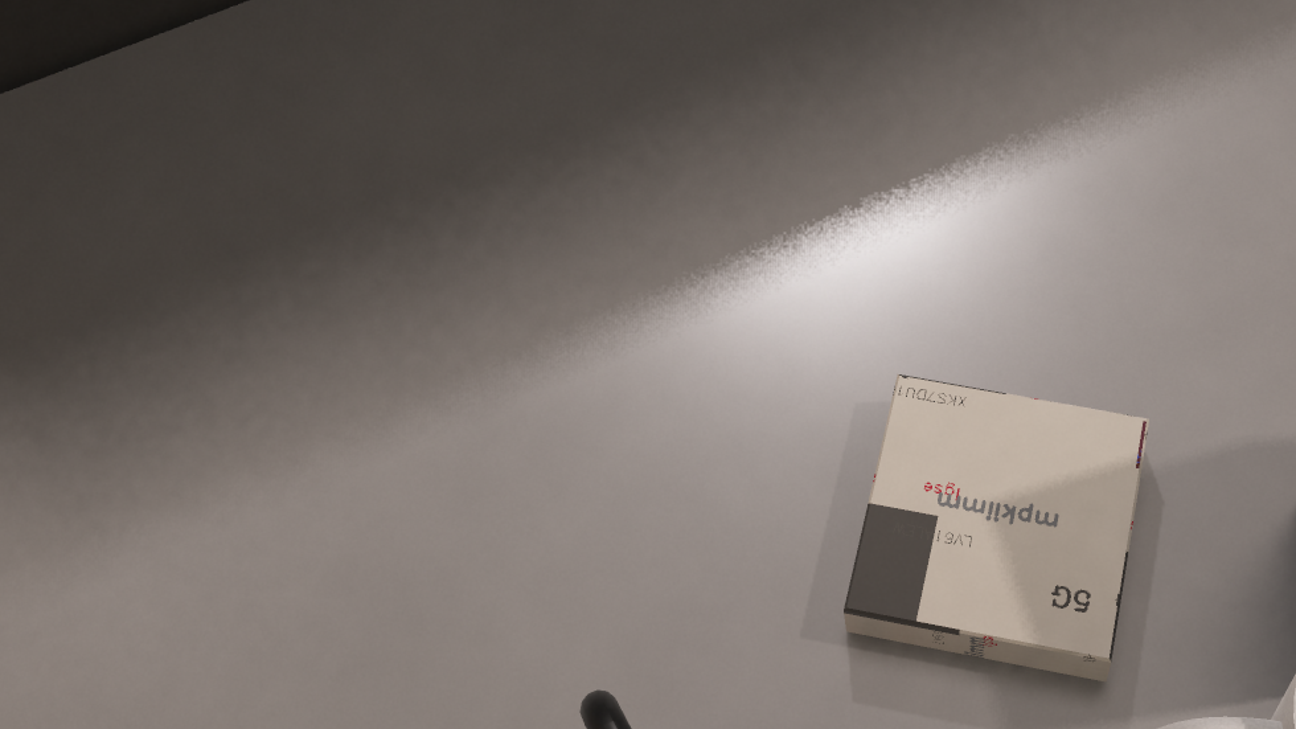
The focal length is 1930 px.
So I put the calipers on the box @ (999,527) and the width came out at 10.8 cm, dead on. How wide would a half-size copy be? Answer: 5.4 cm
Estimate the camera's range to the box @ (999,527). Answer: 78.9 cm
